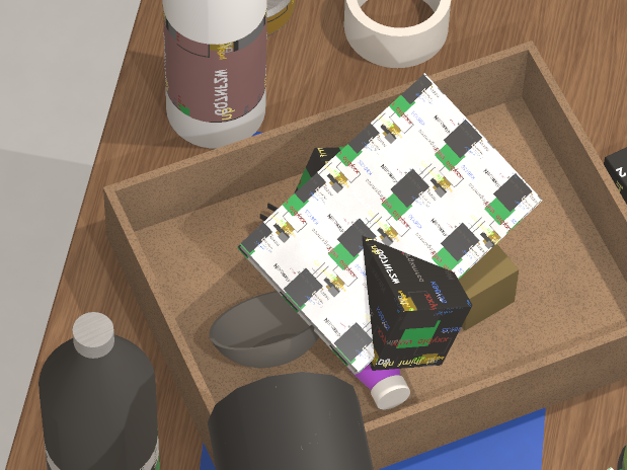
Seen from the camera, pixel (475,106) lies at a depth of 2.77 metres.
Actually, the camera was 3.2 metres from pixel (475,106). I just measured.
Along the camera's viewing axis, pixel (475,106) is 3.2 metres out.
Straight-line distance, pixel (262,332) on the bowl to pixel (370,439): 0.19 metres.
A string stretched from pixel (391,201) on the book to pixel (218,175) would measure 0.22 metres.
